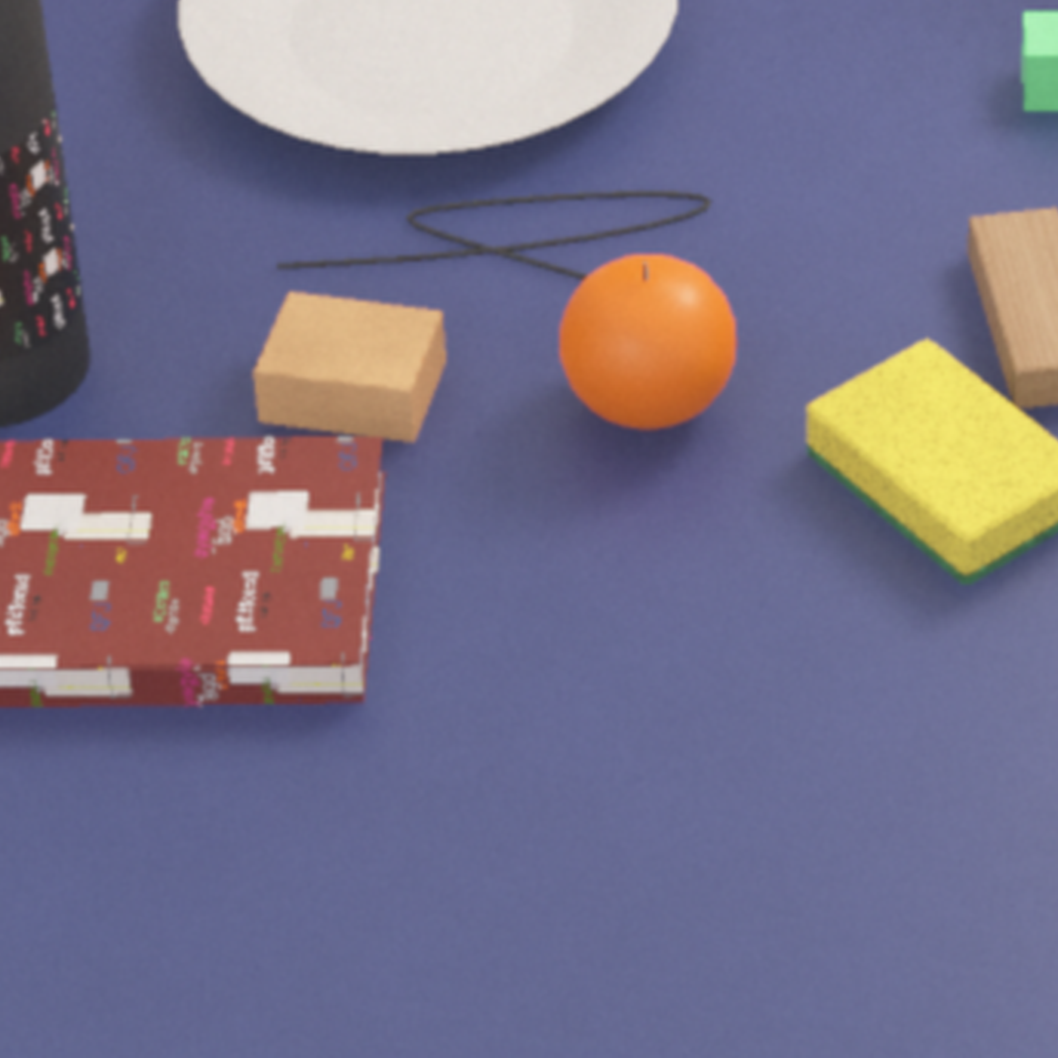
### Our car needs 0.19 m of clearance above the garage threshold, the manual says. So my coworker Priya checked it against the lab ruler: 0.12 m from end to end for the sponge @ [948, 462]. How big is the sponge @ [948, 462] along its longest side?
0.12 m.

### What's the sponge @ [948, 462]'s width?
0.08 m.

